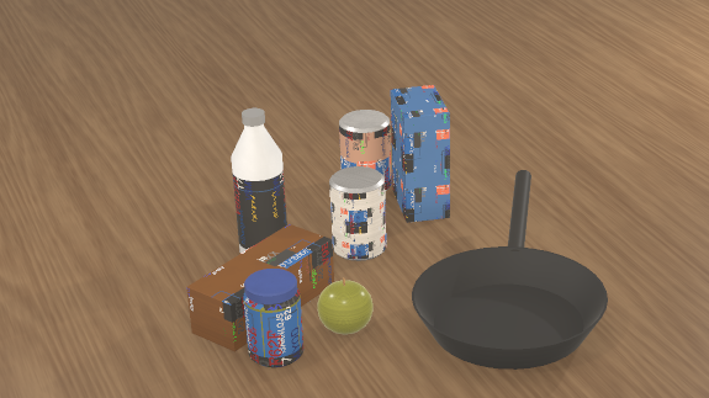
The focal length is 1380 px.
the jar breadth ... 0.2 ft
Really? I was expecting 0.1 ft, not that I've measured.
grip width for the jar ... 0.2 ft
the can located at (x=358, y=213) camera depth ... 6 ft
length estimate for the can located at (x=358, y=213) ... 0.4 ft
